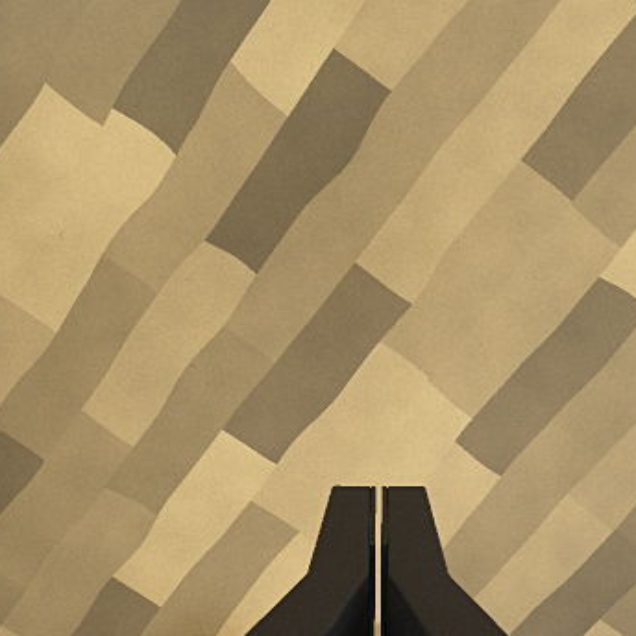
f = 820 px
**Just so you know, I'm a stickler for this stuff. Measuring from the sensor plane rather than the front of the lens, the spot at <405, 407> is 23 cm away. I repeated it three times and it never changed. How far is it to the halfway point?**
11.5 cm

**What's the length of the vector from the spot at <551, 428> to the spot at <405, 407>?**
4.2 cm

